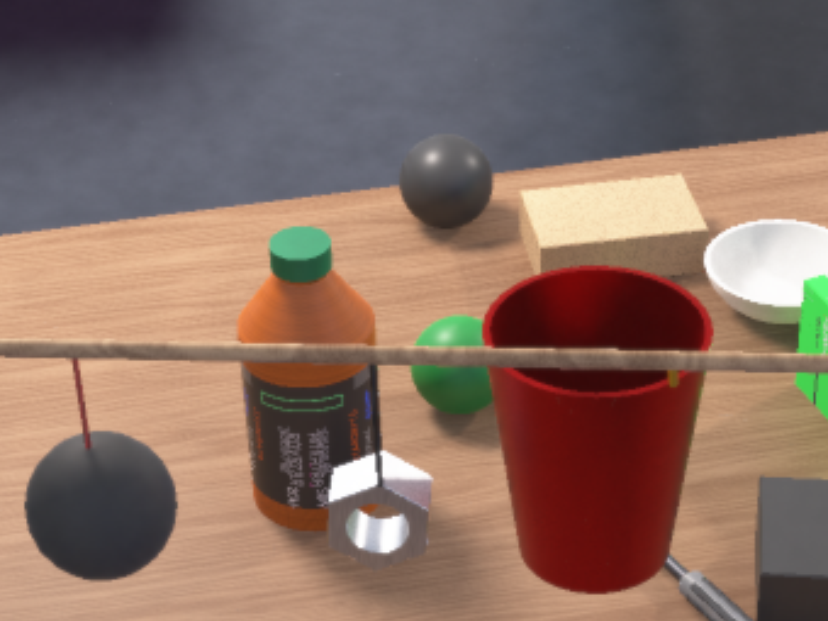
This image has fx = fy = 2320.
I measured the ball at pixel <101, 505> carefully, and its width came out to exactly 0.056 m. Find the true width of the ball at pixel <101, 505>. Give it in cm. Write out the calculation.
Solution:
Physical size ≈ 5.6 cm, as given
No estimate is needed, so the answer is 5.6 cm.
